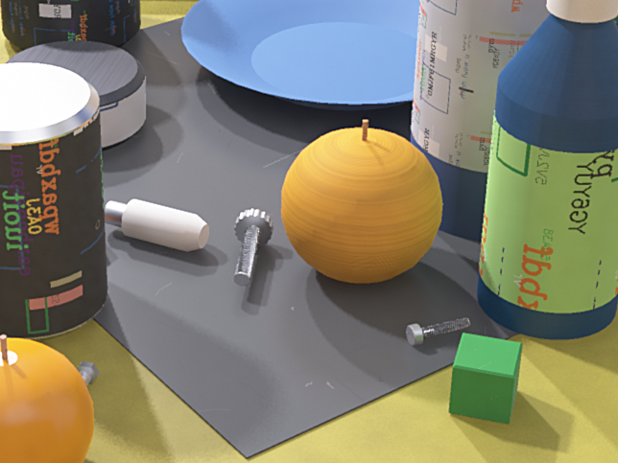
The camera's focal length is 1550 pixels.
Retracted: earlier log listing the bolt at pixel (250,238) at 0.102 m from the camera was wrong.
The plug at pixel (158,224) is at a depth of 0.766 m.
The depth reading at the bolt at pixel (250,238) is 0.761 m.
